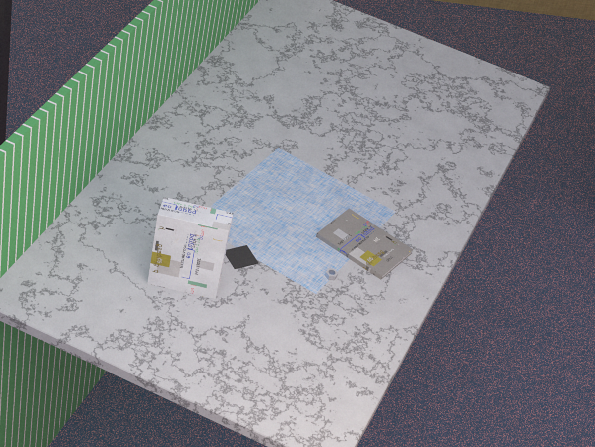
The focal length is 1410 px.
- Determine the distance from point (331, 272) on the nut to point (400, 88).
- 0.8 metres
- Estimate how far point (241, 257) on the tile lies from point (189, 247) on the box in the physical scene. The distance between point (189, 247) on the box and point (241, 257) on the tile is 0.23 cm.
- It looks closer to 0.23 metres, so I'd double-check that 0.23 cm.
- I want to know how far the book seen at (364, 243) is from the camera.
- 3.39 metres
